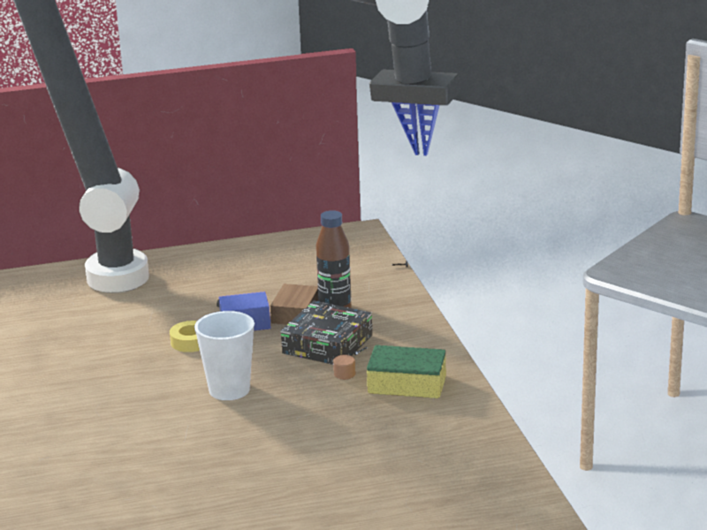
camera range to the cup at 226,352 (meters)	2.08
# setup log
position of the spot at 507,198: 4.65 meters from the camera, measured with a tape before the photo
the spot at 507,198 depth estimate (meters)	4.65
